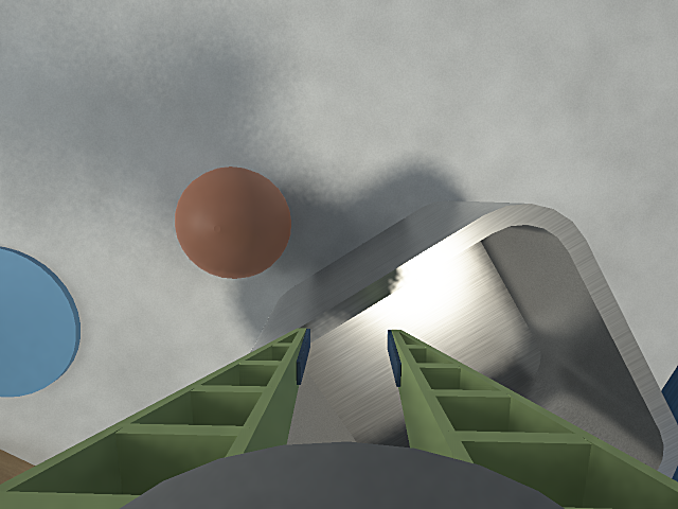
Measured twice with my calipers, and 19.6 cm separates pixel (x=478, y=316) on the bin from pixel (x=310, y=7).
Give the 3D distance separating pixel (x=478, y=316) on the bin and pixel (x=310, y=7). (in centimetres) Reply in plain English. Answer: Going straight from pixel (x=478, y=316) on the bin to pixel (x=310, y=7) covers 19.6 centimeters.
